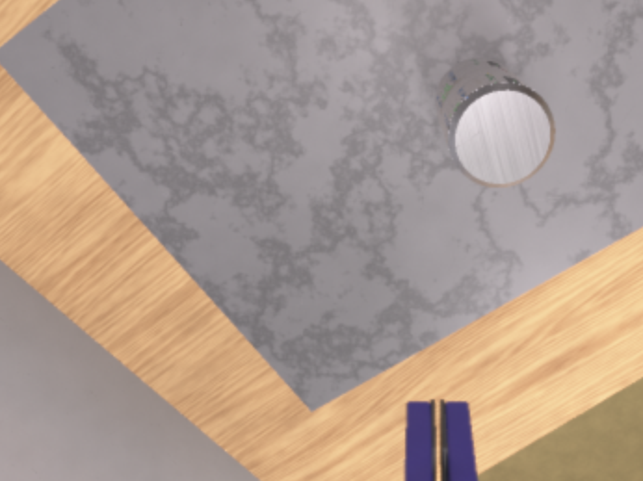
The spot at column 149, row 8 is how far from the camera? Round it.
roughly 48 cm
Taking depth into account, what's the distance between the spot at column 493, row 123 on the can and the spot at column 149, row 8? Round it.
roughly 27 cm
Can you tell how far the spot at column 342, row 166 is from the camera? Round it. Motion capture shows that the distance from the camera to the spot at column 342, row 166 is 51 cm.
51 cm
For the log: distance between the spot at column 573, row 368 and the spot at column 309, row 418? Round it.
roughly 26 cm
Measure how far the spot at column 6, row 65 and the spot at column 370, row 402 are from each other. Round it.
roughly 42 cm
